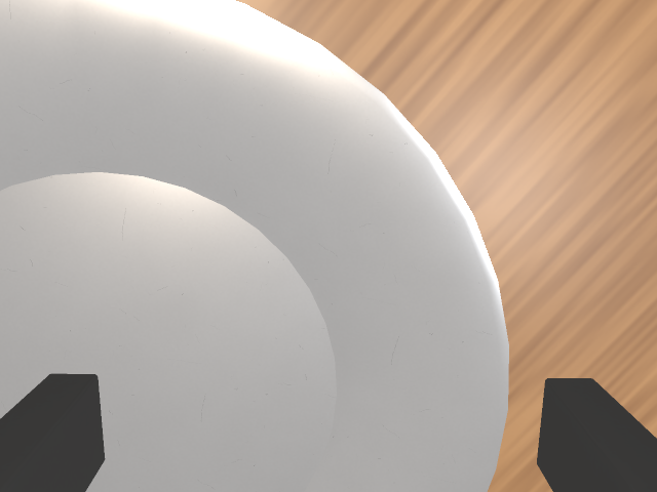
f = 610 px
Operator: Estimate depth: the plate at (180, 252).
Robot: Roughly 17 centimeters
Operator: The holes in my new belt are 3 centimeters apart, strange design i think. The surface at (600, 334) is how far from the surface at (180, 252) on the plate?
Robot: Roughly 13 centimeters
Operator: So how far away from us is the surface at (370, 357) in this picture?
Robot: Roughly 18 centimeters
